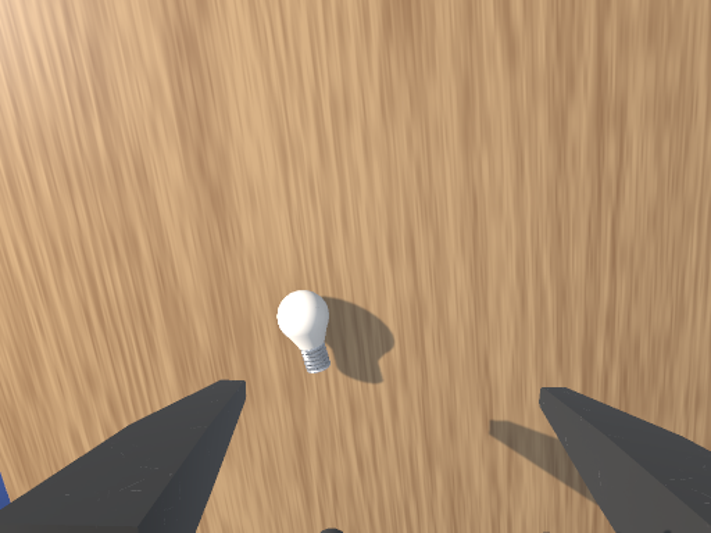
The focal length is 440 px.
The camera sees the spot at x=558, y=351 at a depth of 22.1 cm.
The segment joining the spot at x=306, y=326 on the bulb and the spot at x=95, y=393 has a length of 11.9 cm.
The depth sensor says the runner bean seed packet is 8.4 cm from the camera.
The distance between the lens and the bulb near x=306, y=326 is 19.1 cm.
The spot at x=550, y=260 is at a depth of 21 cm.
